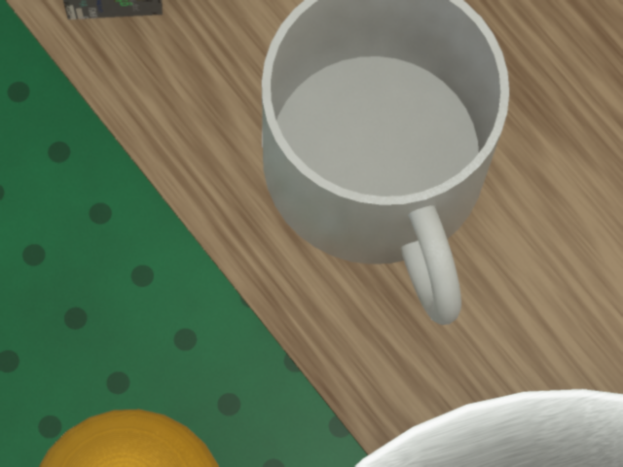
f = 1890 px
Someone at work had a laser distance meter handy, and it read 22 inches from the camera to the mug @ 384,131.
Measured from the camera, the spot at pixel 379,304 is 22 inches away.
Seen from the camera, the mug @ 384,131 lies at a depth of 22 inches.
